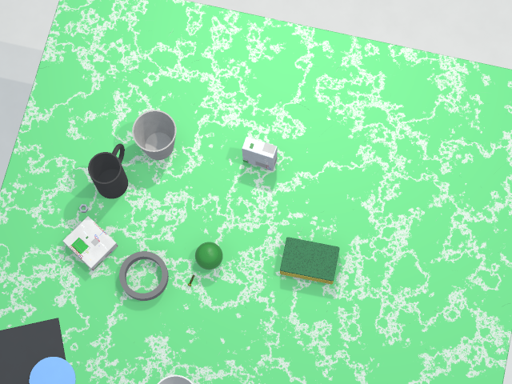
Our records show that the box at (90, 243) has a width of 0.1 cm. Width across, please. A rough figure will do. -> It looks closer to 0.1 m, so I'd double-check that 0.1 cm.
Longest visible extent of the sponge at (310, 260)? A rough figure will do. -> 0.1 m end to end.
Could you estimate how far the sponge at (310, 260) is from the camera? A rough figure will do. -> 2.3 m.
